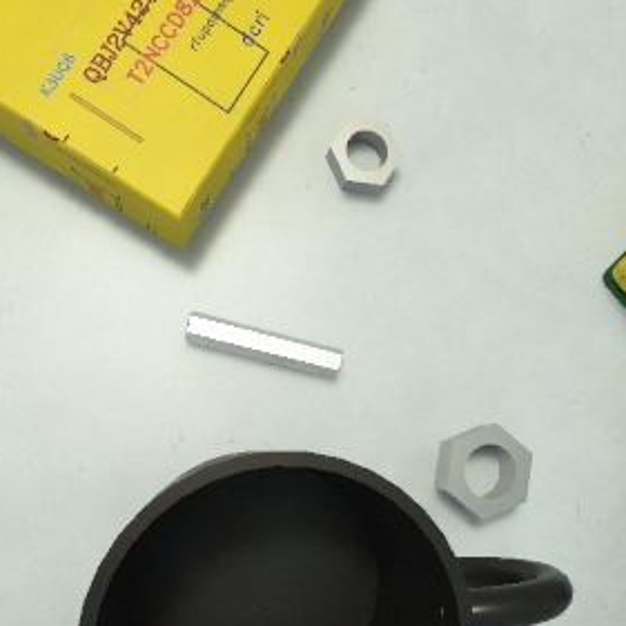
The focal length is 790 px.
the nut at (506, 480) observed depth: 23.7 centimetres
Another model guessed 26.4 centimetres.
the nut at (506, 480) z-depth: 23.7 centimetres
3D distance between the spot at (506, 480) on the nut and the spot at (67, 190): 15.5 centimetres
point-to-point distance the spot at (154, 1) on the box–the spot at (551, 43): 13 centimetres
